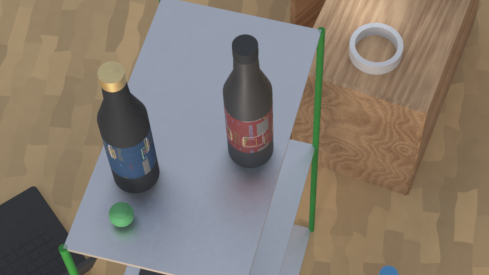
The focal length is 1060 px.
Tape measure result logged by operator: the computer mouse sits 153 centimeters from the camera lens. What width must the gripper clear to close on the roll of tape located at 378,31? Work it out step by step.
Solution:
Depth ≈ 186.2 cm
Edges: (349, 48), (403, 48)
Size in the image = 403 - 349 = 54 px
Physical size = depth * size in the image / focal length = 186.2 * 54 / 1060 = 9.5 cm
